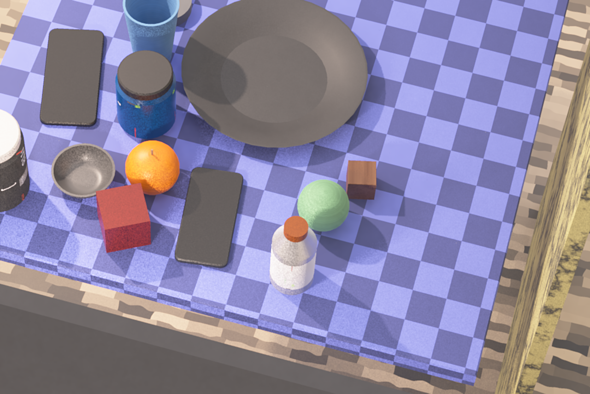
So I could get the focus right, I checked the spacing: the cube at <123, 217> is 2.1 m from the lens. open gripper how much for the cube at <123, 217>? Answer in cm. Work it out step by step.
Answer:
Distance = 210.0 cm, as given
Opposite edges: (99, 222), (148, 213)
Apparent size = sqrt((148 - 99)^2 + (222 - 213)^2) = 50 px
Focal length: about 1880 px
True size = distance * apparent size / focal length = 210.0 * 50 / 1880 = 5.6 cm
